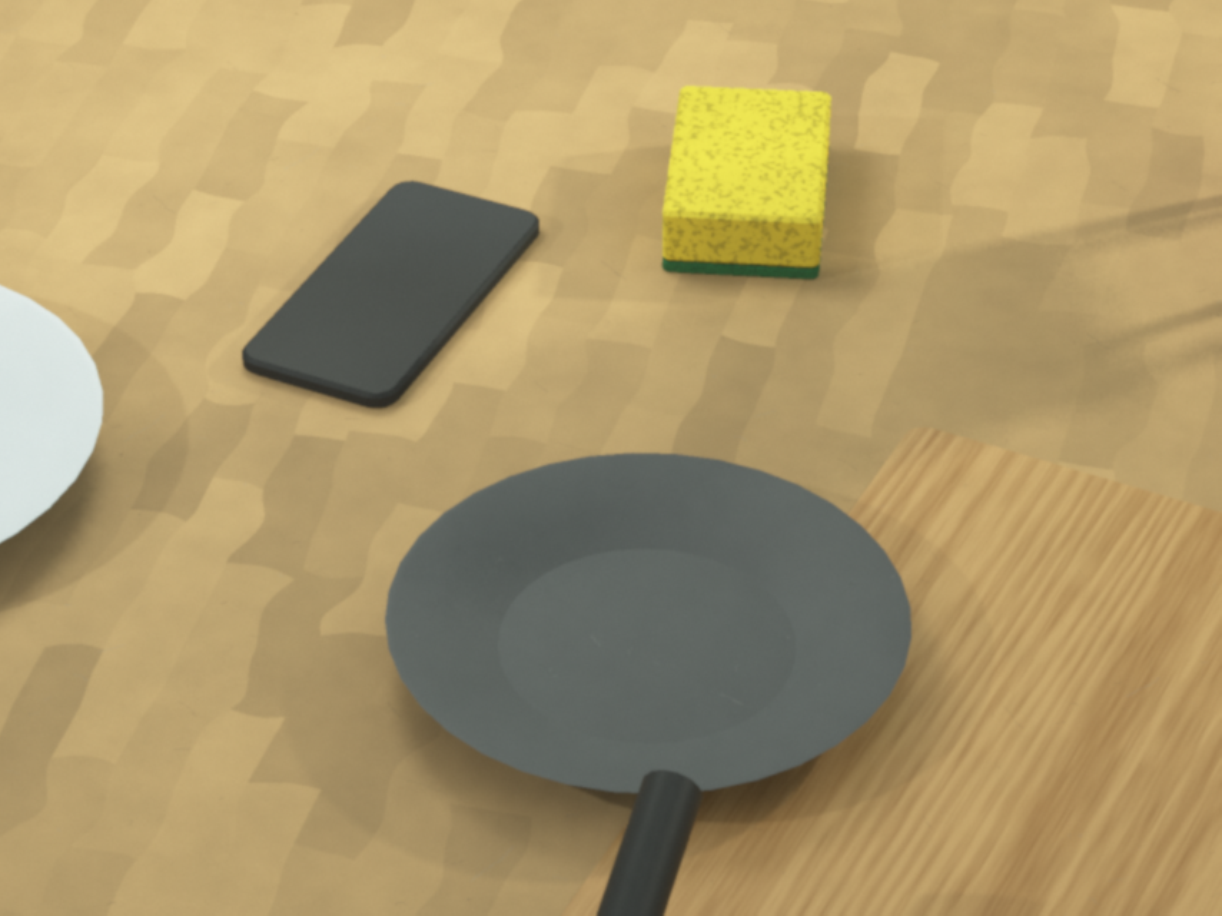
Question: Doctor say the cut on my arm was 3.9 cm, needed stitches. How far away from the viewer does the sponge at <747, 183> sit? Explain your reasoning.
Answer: Actual size ≈ 6.9 cm
Edges: (667, 178), (824, 186)
Apparent size = √((824 - 667)² + (186 - 178)²) = 157 px
Focal length ≈ 3730 px
Distance = focal length × actual size / apparent size = 3730 × 6.9 / 157 = 163.9 cm
